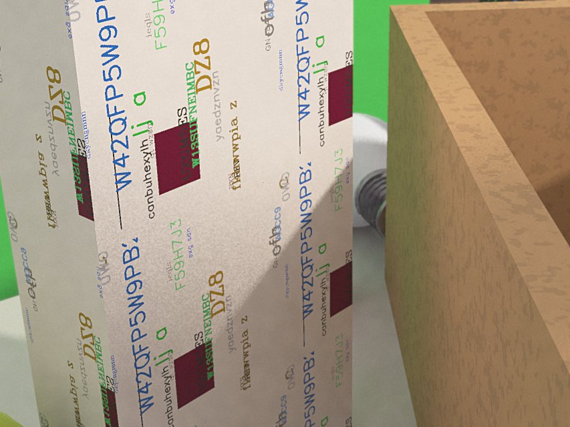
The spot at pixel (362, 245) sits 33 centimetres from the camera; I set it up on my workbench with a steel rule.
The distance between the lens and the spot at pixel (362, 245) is 33 centimetres.
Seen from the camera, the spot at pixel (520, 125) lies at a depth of 27.9 centimetres.
